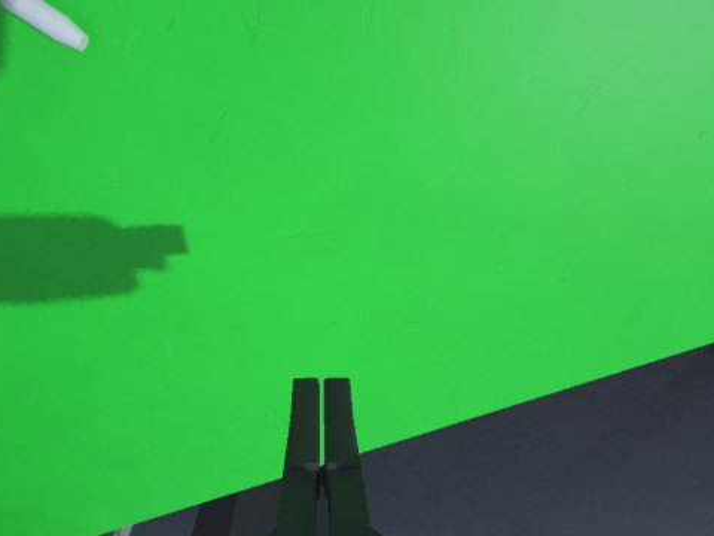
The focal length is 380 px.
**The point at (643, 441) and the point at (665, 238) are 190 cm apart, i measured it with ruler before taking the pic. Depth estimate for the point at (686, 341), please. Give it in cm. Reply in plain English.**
Seen from the camera, the point at (686, 341) lies at a depth of 24.8 centimetres.

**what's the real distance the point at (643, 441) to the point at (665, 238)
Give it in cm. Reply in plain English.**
The 3D distance between the point at (643, 441) and the point at (665, 238) comes to 190 centimetres.

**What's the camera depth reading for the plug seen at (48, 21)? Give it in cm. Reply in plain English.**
The range from the camera to the plug seen at (48, 21) is 12.7 centimetres.

